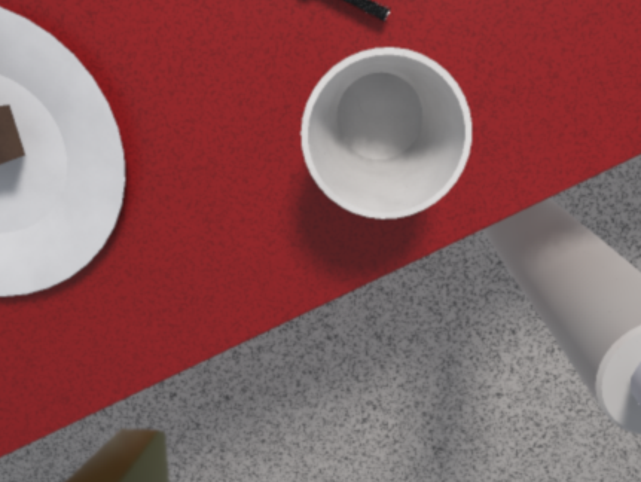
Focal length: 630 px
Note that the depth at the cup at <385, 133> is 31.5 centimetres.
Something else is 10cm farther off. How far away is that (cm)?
41.5cm
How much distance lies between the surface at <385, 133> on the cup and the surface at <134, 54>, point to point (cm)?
about 12.9cm
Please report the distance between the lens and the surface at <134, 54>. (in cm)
about 31.3cm
